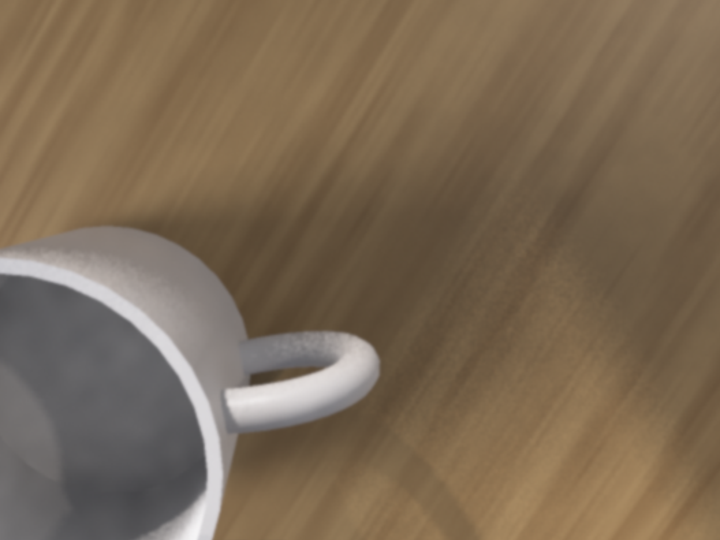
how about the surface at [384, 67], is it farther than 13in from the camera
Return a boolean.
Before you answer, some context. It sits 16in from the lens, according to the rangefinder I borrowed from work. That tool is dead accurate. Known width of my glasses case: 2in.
true
